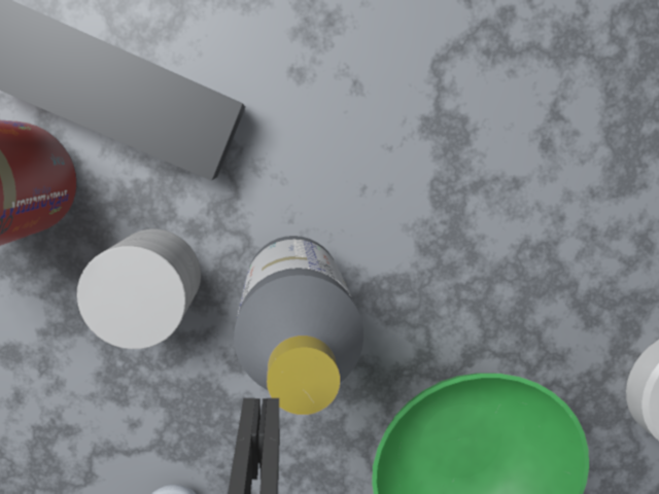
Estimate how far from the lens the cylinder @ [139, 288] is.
11.3 inches.

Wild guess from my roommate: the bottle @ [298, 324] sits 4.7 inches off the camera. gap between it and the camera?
8.9 inches.

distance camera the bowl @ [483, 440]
15.6 inches.

